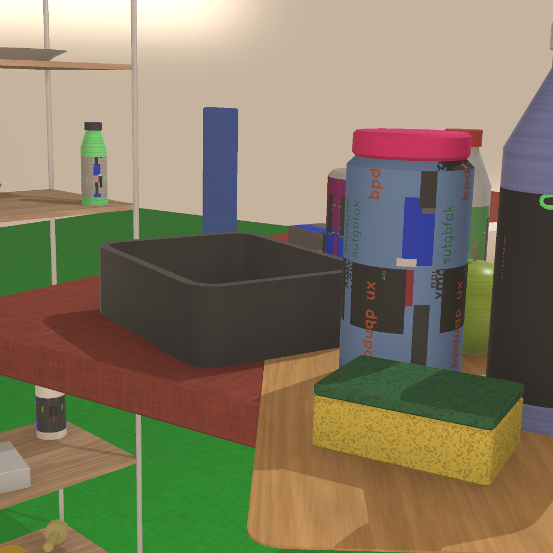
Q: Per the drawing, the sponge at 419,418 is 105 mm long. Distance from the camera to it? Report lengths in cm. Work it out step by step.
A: Actual size ≈ 10.5 cm (from the question)
Endpoints: (313, 401), (520, 437)
Size in pixels = √((520 - 313)² + (437 - 401)²) = 210 px
Focal length ≈ 880 px
Depth = focal length × actual size / size in pixels = 880 × 10.5 / 210 = 44.0 cm
